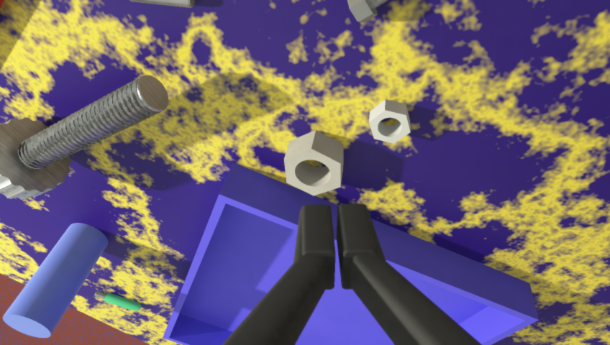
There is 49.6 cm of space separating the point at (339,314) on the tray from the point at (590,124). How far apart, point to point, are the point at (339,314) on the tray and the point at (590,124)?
49.6 cm

